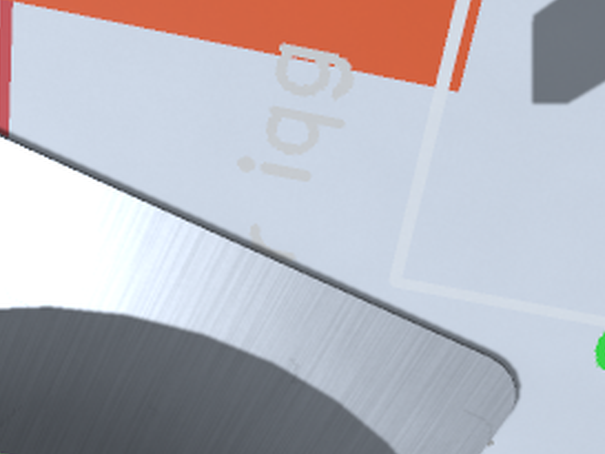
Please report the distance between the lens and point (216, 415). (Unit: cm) 19.9
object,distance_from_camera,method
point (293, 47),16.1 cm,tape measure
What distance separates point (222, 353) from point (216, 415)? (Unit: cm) 1.6
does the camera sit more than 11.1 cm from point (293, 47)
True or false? true
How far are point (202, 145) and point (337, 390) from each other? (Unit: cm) 5.7
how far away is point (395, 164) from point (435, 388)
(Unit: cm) 4.9
